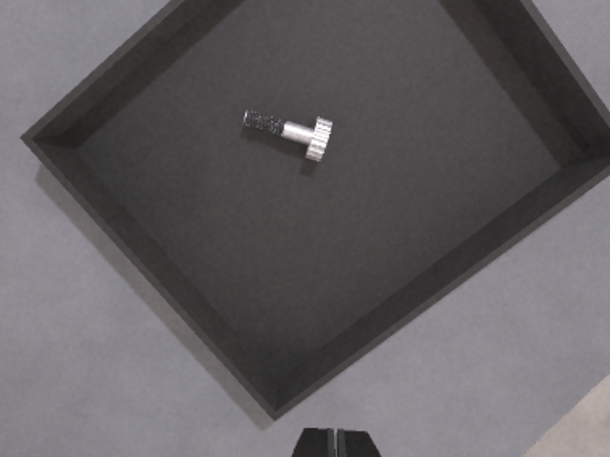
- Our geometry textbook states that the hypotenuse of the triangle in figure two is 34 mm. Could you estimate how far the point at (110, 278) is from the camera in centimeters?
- 27.9 centimeters, roughly.
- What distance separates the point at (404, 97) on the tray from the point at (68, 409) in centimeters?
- Close to 23.7 centimeters.
